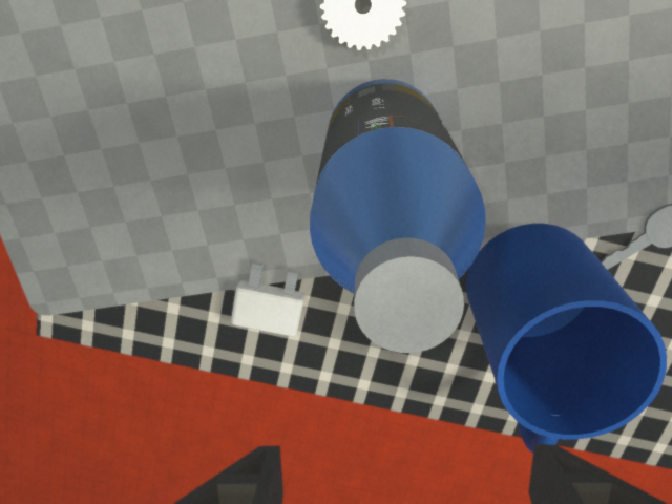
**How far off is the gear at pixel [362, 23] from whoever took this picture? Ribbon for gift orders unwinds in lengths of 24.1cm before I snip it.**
~31.4cm.

